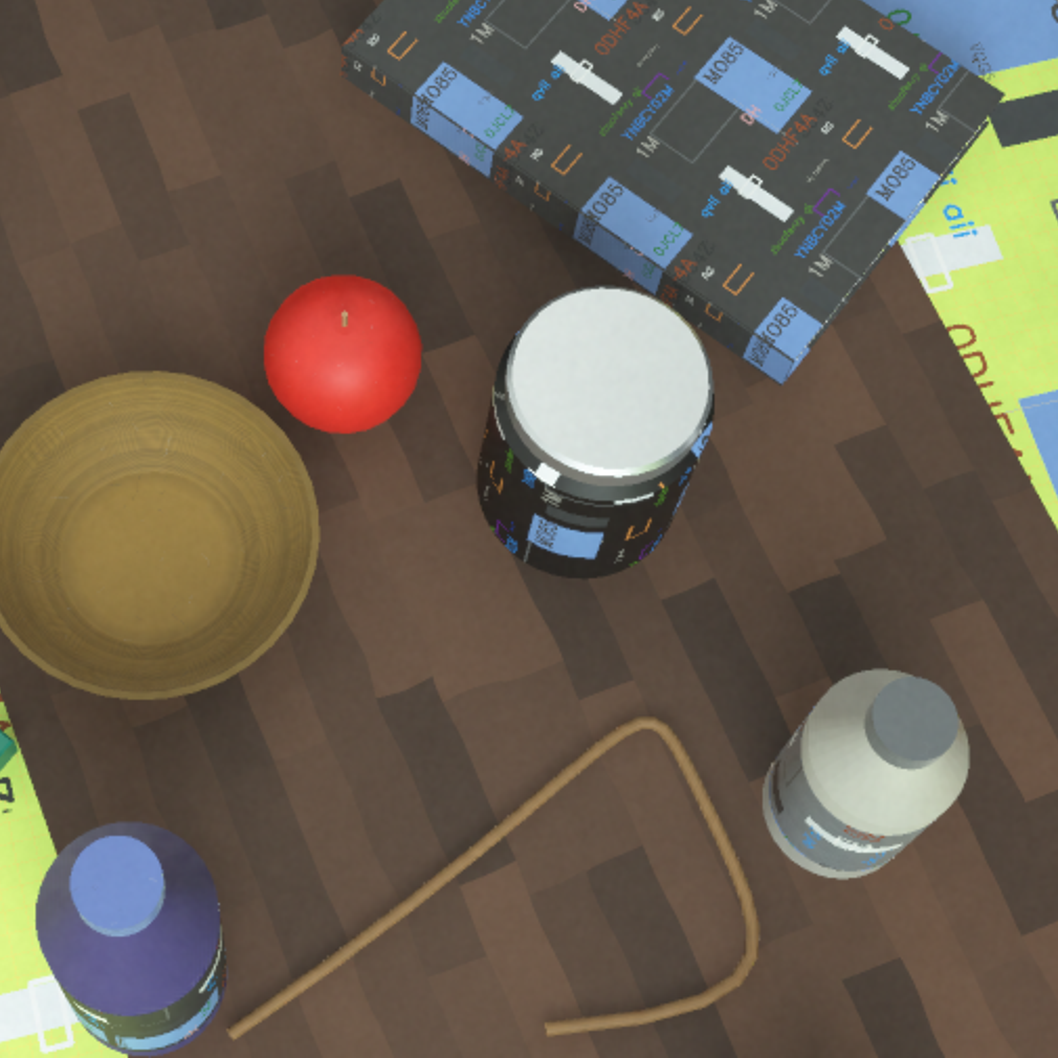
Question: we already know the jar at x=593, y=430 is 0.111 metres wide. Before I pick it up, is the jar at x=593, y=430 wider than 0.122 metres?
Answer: No

